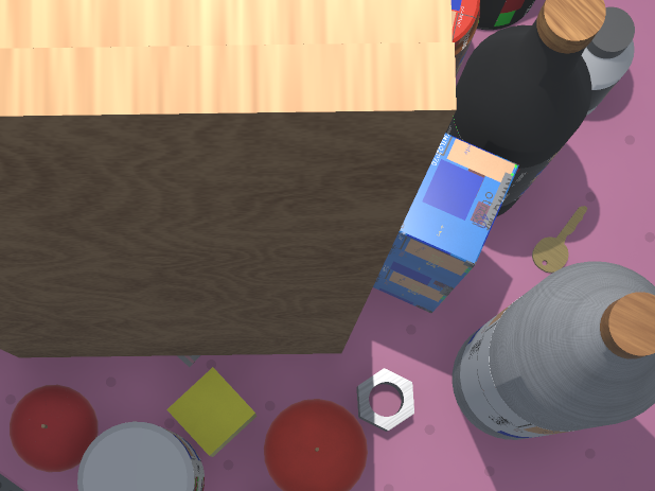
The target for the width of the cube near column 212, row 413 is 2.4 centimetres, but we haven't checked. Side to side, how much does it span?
About 4.2 centimetres.
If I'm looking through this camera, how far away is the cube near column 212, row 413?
About 81.9 centimetres.
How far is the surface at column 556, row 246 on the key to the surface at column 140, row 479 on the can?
About 35.3 centimetres.
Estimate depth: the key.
About 86.9 centimetres.
